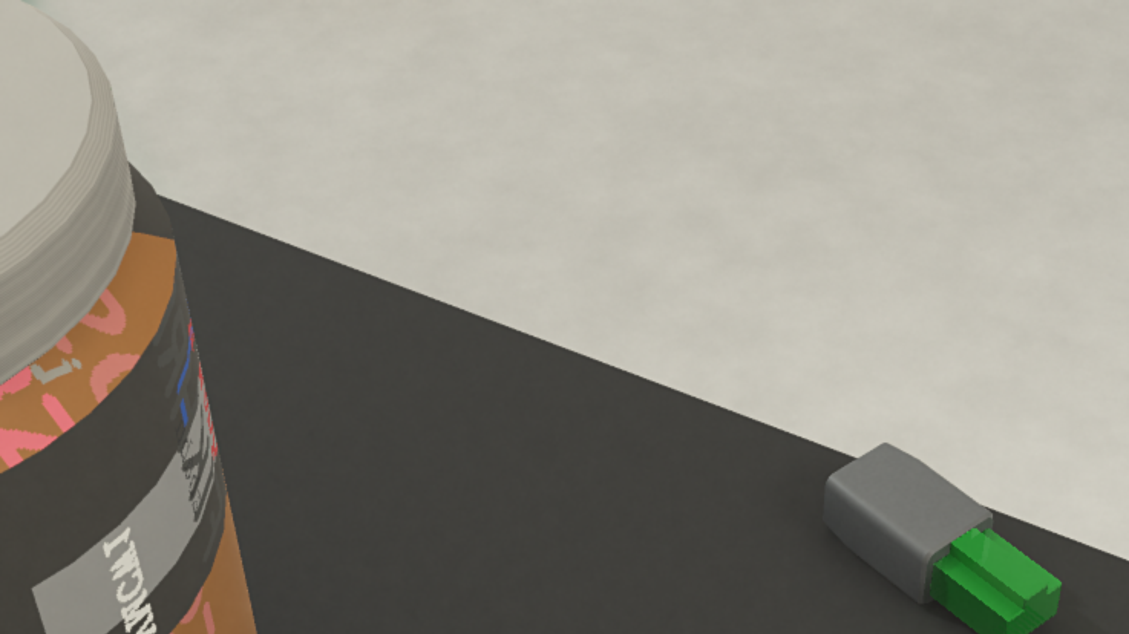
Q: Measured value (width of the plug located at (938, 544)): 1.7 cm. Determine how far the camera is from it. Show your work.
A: Physical size = 1.7 cm, as given
Opposite edges: (905, 591), (976, 503)
Apparent size = √((976 − 905)² + (591 − 503)²) = 113 px
Focal length ≈ 2040 px
Distance = focal length × physical size ÷ apparent size = 2040 × 1.7 ÷ 113 = 30.7 cm
